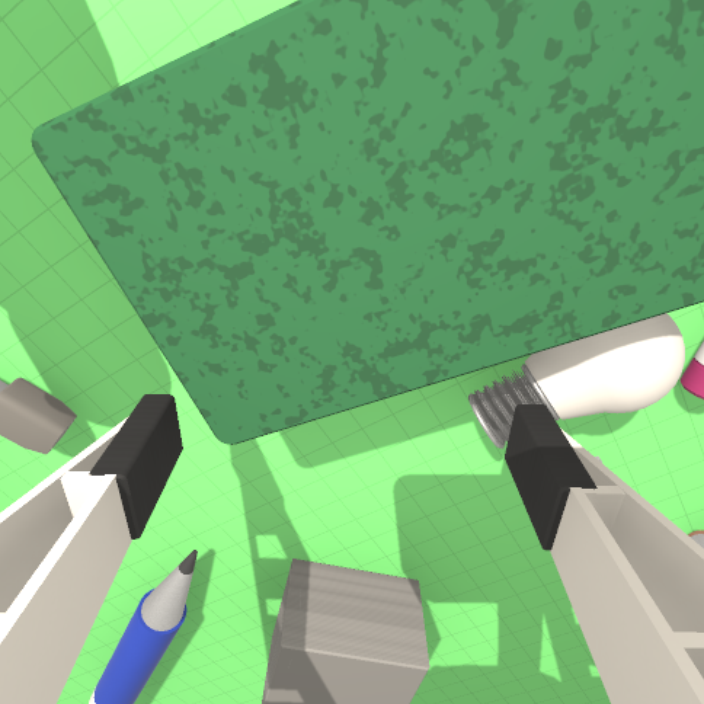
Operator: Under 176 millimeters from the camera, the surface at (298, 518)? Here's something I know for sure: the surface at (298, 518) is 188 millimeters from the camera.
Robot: No
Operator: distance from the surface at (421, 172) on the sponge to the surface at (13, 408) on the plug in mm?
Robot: 142
